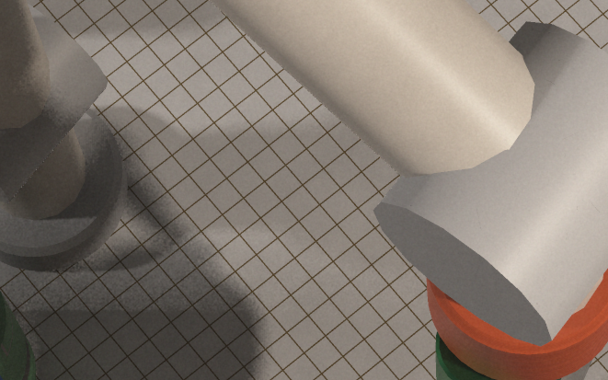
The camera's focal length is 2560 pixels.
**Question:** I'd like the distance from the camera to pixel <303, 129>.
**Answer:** roughly 1.42 metres

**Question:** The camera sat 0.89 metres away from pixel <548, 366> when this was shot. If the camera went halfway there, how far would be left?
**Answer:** 0.445 metres

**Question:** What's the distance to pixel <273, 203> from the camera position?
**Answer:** roughly 1.404 metres

